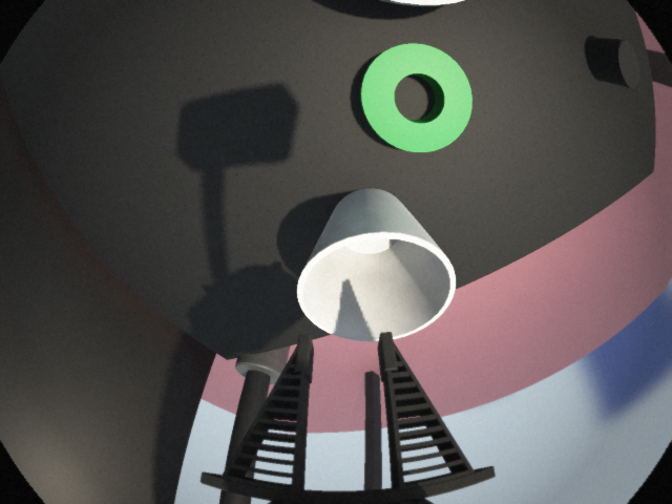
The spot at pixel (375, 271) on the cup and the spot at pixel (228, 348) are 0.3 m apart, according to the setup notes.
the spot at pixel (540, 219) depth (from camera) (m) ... 0.174
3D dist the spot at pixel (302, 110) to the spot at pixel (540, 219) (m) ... 0.235
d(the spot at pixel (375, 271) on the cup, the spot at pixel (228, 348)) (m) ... 0.3
